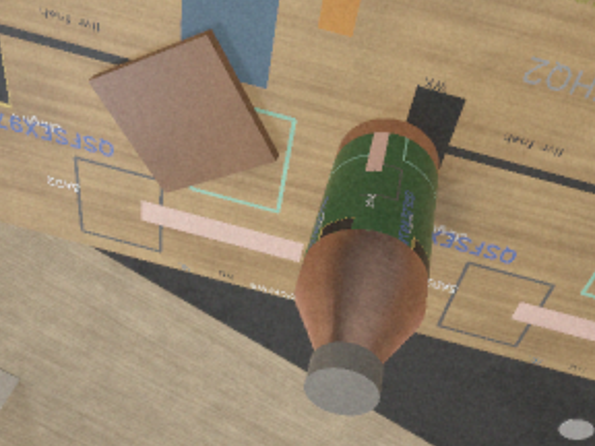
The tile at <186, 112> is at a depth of 37 cm.
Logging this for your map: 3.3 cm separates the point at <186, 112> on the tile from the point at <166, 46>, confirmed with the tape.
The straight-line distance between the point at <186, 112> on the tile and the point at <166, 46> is 3.3 cm.
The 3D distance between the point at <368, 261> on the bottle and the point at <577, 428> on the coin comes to 28.8 cm.
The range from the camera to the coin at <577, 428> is 43.5 cm.
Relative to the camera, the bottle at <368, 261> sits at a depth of 24.2 cm.
